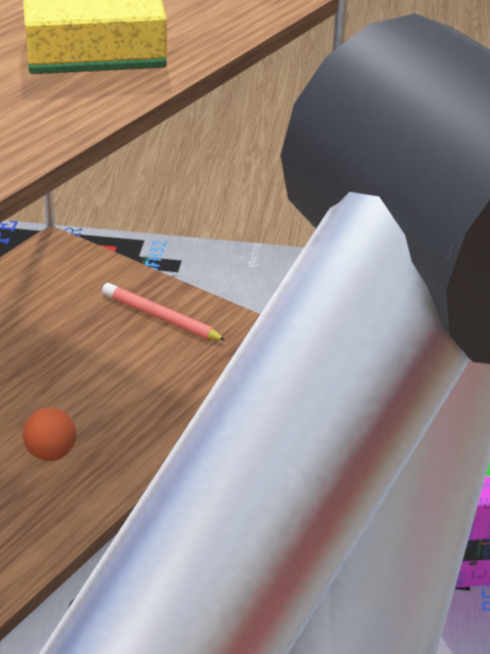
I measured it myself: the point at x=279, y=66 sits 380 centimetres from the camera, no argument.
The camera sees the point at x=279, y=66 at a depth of 380 centimetres.
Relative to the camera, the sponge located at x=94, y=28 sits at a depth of 106 centimetres.
